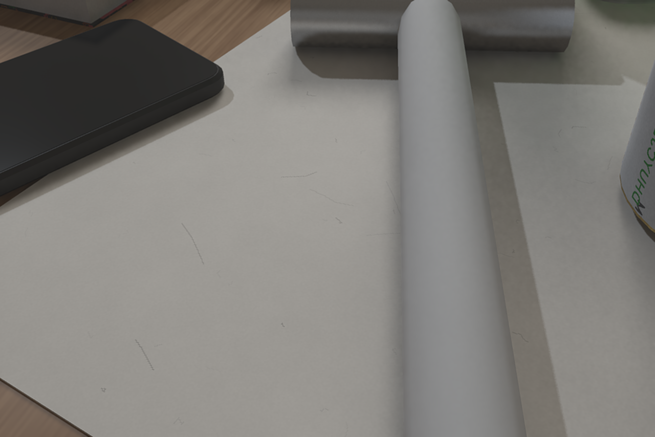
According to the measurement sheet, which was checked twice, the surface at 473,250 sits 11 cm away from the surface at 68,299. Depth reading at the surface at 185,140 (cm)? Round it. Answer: 26 cm.
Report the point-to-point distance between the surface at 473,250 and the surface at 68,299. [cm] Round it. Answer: 11 cm.
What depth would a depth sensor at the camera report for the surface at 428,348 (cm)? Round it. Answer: 16 cm.
